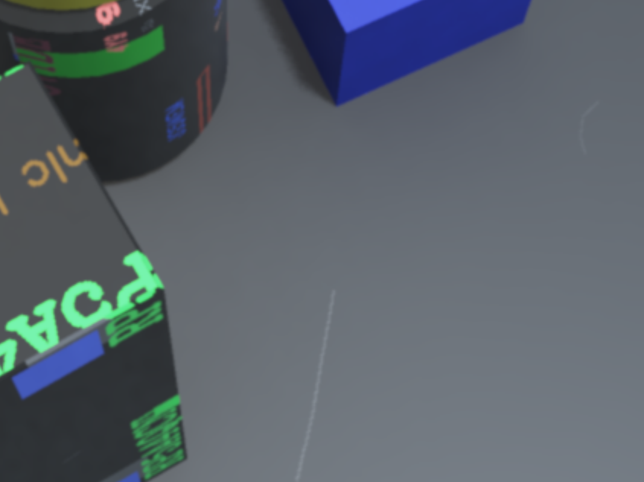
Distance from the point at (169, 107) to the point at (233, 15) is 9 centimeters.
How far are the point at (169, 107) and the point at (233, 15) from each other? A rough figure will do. 9 centimeters
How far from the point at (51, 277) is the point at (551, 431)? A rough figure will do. 30 centimeters
